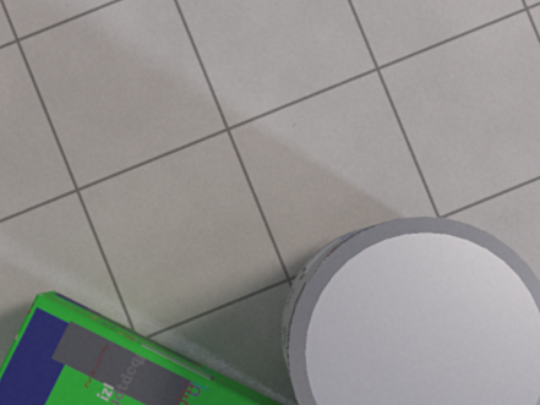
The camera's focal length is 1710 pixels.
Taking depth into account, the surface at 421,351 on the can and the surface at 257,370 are 13 cm apart.
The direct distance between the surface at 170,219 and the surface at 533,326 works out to 16 cm.
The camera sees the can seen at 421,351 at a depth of 41 cm.
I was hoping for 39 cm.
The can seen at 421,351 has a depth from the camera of 41 cm.
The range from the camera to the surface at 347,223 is 53 cm.
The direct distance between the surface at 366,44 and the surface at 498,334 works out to 15 cm.
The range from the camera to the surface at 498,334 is 41 cm.
